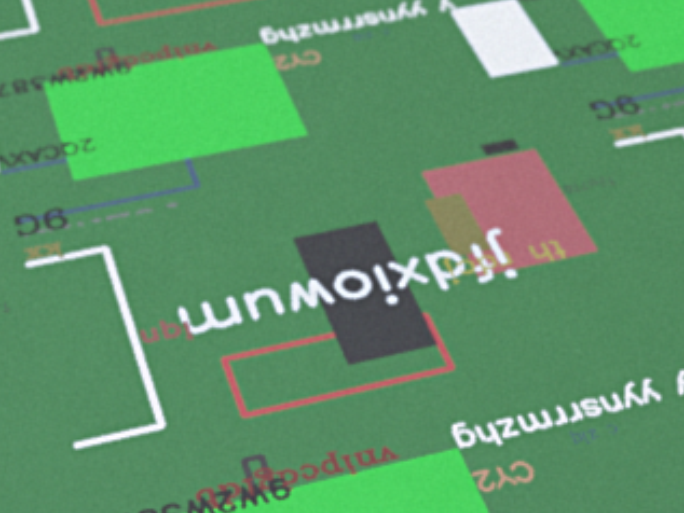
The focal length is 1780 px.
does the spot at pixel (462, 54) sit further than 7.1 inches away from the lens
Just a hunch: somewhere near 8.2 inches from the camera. yes
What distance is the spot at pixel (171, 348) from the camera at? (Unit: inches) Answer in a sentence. The spot at pixel (171, 348) sits 7.8 inches from the camera.
